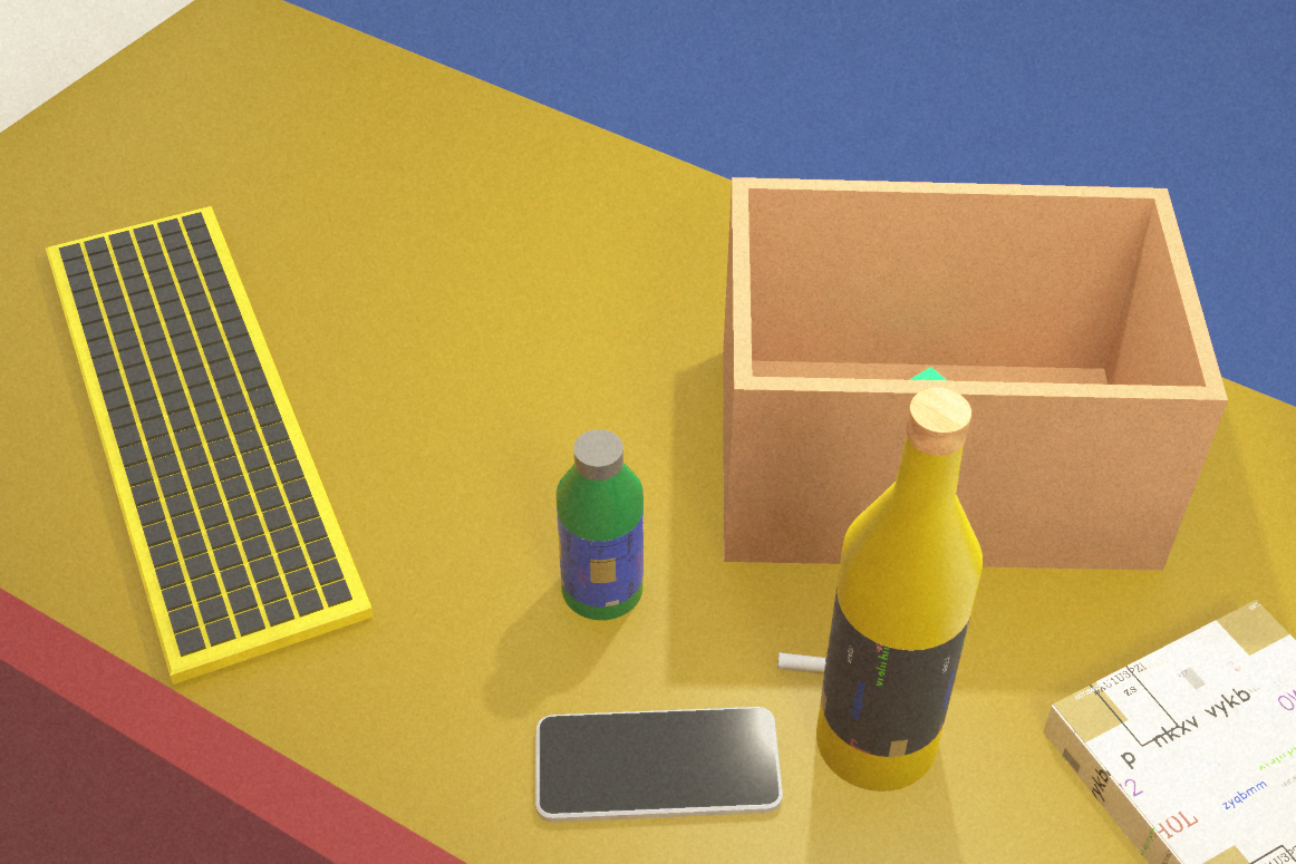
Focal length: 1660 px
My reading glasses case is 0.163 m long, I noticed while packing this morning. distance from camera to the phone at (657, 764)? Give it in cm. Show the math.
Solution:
Real size: about 14.7 cm
Edge pixels: (536, 769), (778, 758)
Apparent size = sqrt((778 - 536)^2 + (769 - 758)^2) = 242 px
Distance = focal length * real size / apparent size = 1660 * 14.7 / 242 = 100.8 cm
